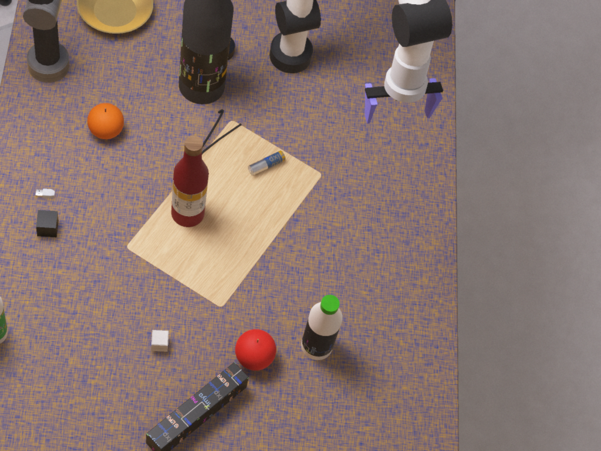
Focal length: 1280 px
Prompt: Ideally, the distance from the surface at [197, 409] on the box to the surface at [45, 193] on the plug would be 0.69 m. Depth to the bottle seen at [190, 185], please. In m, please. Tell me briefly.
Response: 2.17 m or so.

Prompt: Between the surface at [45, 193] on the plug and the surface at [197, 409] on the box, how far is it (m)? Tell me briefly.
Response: About 0.5 m.

